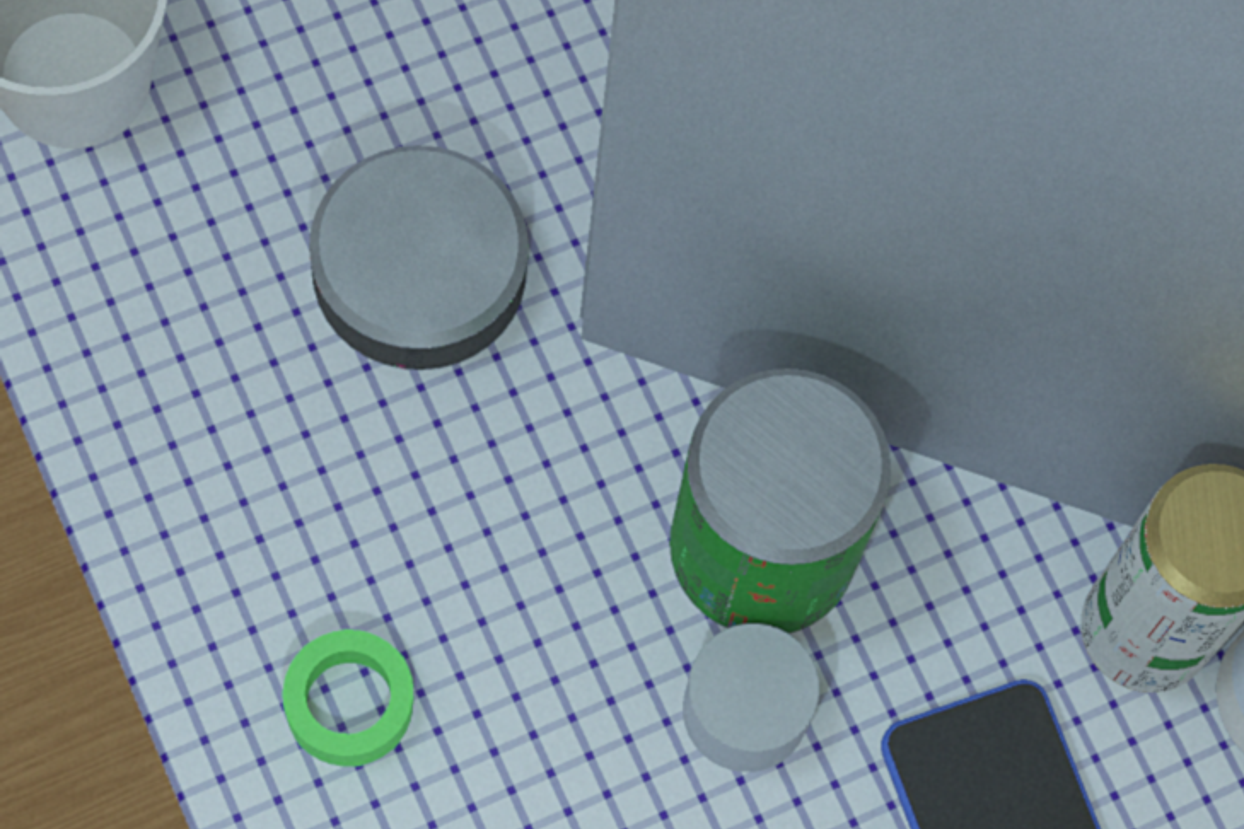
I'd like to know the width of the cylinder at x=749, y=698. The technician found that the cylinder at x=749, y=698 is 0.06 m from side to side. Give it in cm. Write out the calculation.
Real span ≈ 6.0 cm, as given
Answer: 6.0 cm
